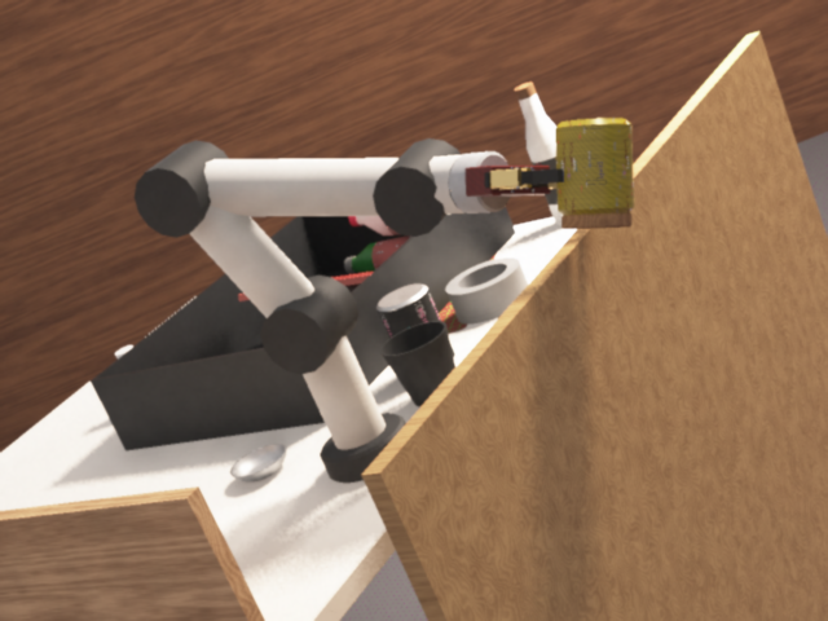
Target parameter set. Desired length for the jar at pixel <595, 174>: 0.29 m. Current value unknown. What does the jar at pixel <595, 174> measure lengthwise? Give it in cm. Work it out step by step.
Depth ≈ 152.7 cm
Edge pixels: (592, 120), (597, 228)
Size in the image = √((597 - 592)² + (228 - 120)²) = 108 px
Focal length ≈ 1500 px
Physical size = depth × size in the image / focal length = 152.7 × 108 / 1500 = 11.0 cm
